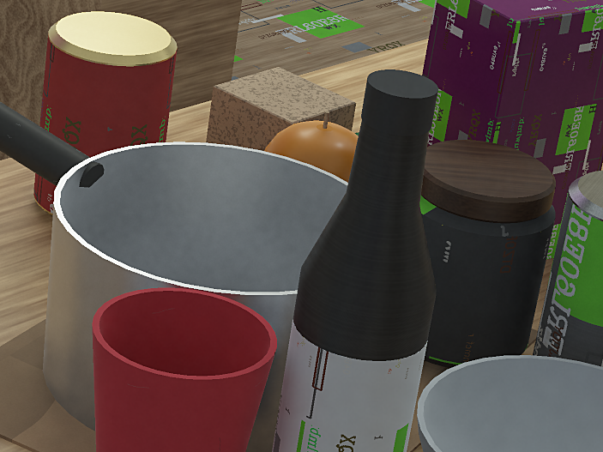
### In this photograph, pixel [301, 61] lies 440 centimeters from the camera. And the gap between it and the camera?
440 centimeters

